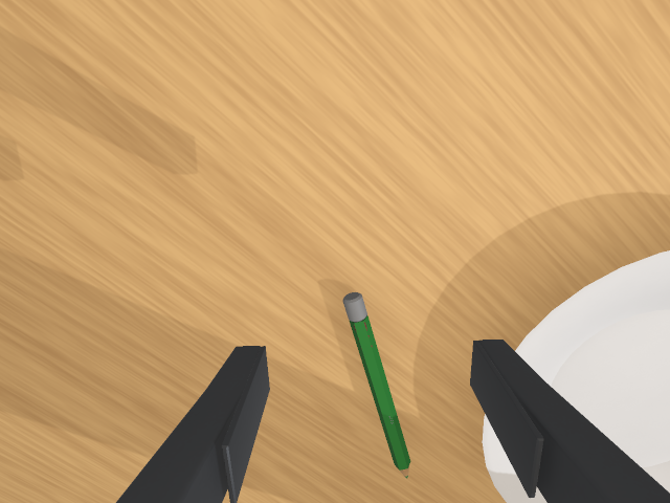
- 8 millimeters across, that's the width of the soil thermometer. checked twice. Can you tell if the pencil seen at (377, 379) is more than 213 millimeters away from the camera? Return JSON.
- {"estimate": false}
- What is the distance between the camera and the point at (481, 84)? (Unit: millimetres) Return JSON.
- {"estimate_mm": 144}
